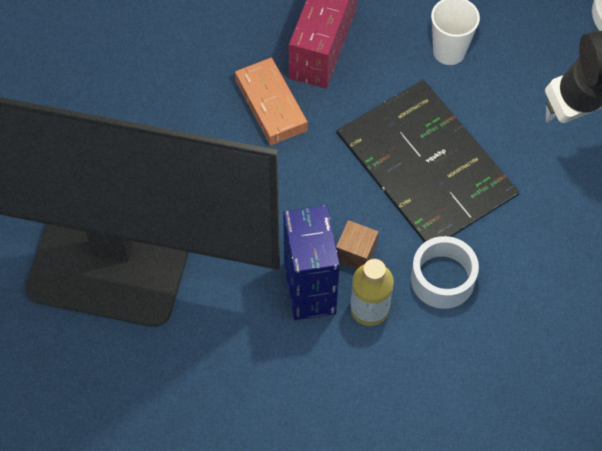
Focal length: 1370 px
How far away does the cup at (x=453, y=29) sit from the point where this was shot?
About 2.21 m.

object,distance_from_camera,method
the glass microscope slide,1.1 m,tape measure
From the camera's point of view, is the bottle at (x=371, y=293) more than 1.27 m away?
yep

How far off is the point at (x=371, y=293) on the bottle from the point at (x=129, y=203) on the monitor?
Straight line: 0.36 m.

